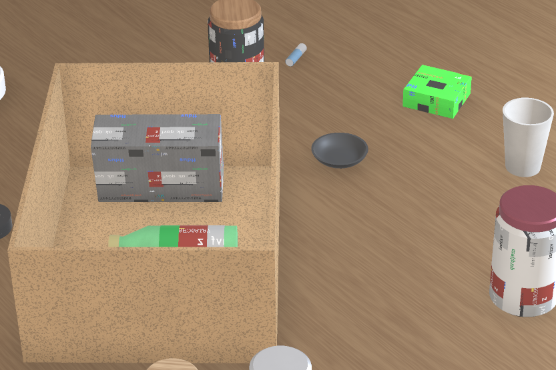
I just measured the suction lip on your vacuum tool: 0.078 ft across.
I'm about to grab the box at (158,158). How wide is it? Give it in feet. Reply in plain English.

The span of the box at (158,158) from edge to edge is 0.4 ft.

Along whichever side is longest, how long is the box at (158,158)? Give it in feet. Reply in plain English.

Along its longest axis, the box at (158,158) measures 0.6 ft.

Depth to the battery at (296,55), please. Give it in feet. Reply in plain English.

Along the camera's viewing axis, the battery at (296,55) is 7.6 ft out.

